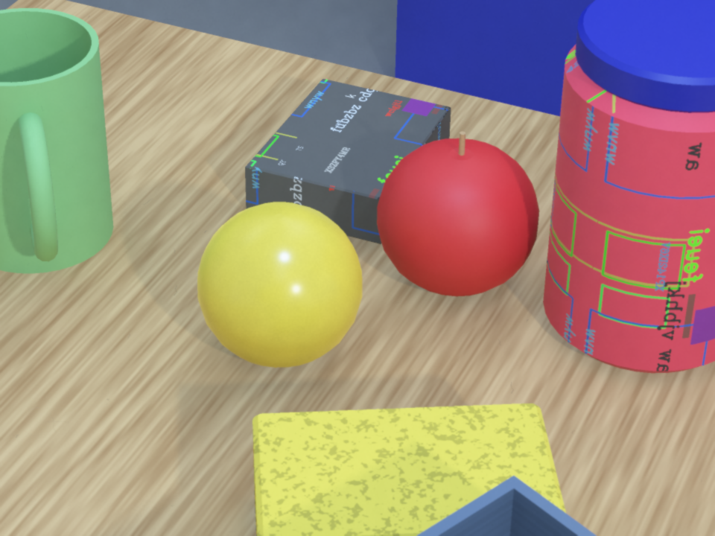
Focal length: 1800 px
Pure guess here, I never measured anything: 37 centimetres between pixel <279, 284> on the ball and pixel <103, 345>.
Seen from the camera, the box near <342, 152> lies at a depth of 82.3 centimetres.
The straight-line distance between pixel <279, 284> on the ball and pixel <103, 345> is 9.6 centimetres.
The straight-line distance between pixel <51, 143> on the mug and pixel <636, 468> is 27.5 centimetres.
